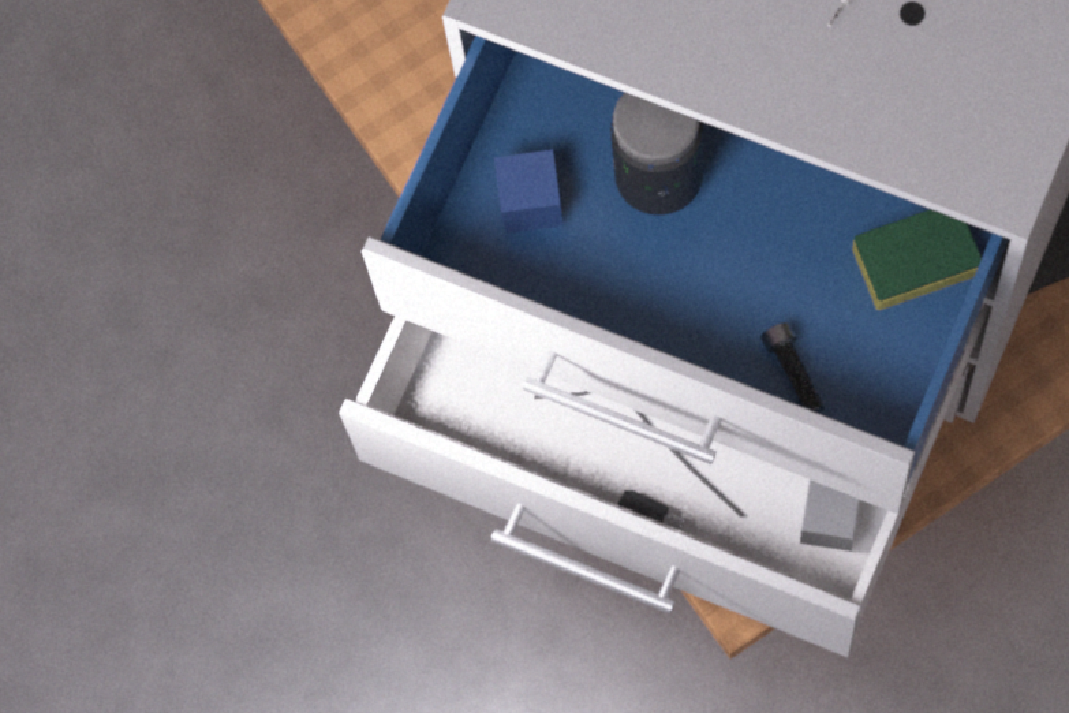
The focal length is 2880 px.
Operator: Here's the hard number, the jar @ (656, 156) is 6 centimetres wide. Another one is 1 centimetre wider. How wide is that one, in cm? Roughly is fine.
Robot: 7 centimetres
